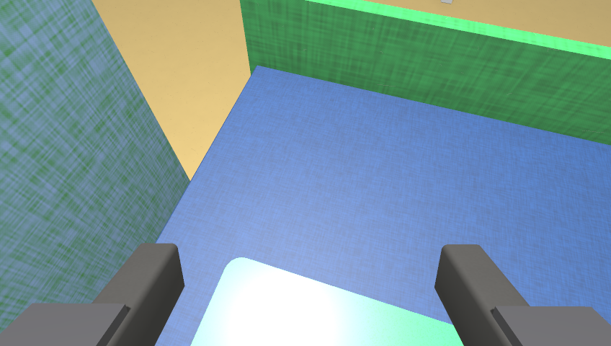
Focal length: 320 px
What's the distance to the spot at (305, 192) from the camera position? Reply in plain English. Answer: Depth: 33.4 centimeters.
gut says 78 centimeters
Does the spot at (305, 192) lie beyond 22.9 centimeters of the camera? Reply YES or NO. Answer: YES.
